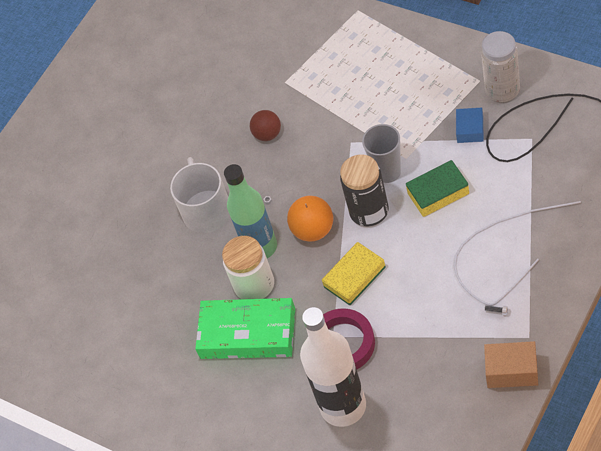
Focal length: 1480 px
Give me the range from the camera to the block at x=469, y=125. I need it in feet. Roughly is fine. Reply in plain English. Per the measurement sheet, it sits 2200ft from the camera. Roughly 9ft. The 2200ft figure must have the wrong number or unit.
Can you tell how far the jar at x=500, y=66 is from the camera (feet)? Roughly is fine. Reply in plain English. 8ft from the camera.
